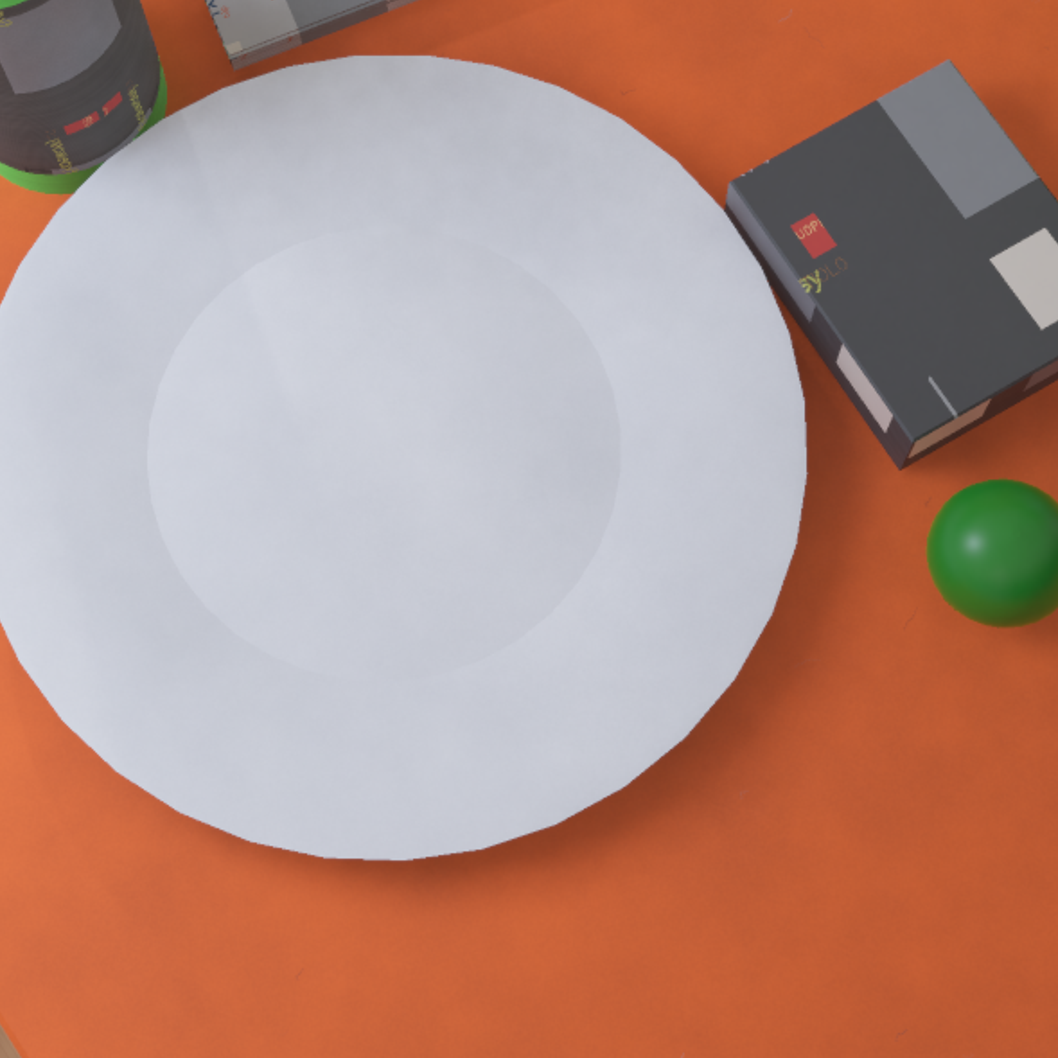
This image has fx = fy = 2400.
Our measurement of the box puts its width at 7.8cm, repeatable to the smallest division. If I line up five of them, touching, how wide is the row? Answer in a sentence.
It works out to 39cm.
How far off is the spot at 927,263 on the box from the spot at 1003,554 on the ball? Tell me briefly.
Straight line: 8.7cm.
